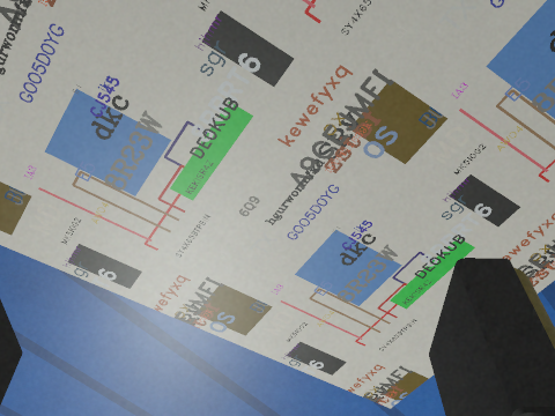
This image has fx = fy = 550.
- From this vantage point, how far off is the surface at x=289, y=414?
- 23.9cm
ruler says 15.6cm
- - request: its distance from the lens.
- 15.6cm
